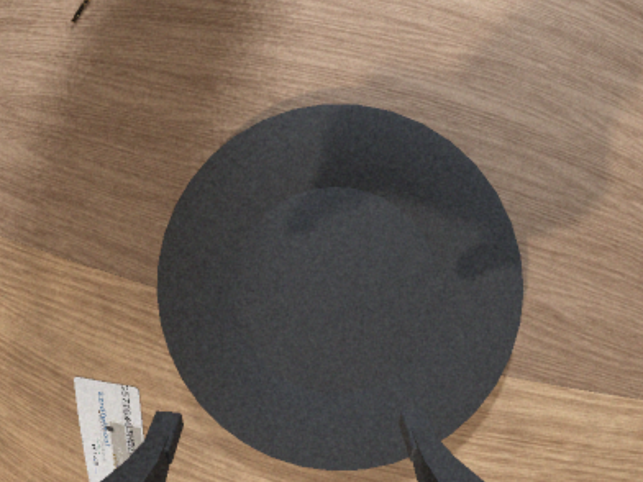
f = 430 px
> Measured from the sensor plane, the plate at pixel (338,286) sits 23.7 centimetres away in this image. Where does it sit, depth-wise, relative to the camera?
23.7 centimetres
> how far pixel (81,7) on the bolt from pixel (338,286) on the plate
about 30 centimetres
